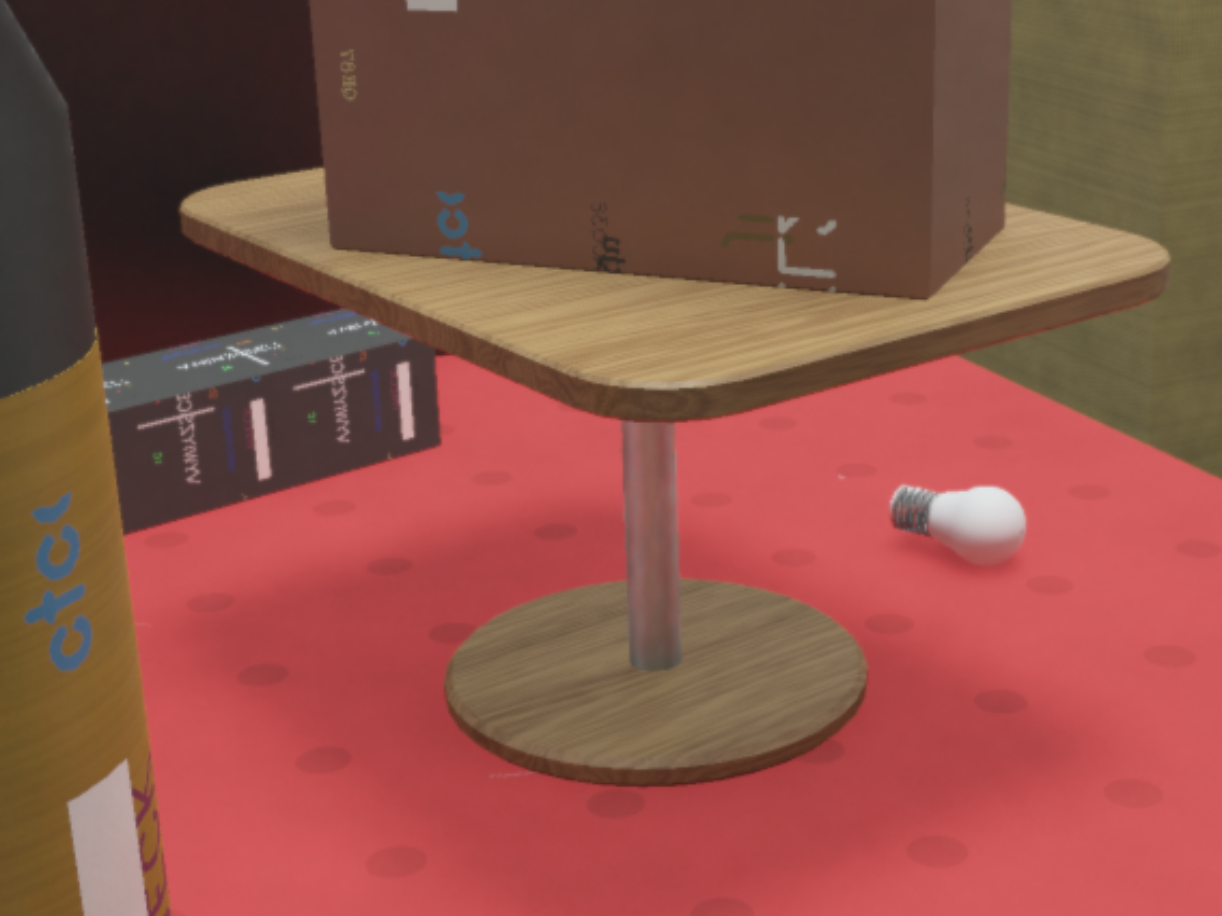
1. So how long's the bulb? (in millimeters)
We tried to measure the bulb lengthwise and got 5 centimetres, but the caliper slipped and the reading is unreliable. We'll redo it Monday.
41 millimeters end to end.
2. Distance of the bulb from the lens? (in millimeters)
The camera is 606 millimeters from the bulb.
